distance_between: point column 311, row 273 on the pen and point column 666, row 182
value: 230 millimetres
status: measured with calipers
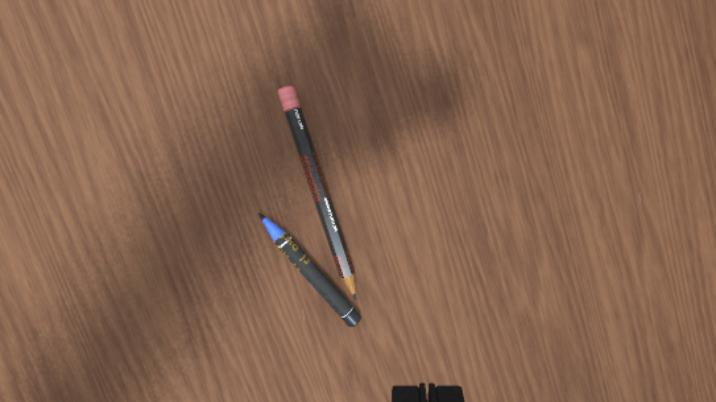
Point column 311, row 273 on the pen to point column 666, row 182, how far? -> 230 millimetres
